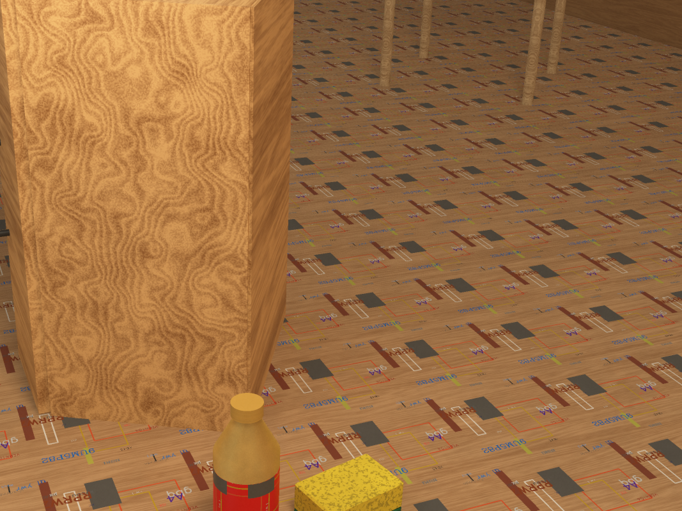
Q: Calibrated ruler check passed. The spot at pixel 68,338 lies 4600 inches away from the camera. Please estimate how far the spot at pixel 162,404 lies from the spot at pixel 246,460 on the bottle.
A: 10.7 inches
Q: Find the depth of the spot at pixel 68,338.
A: That 4600 inches doesn't fit this picture. I'd estimate 43 inches.
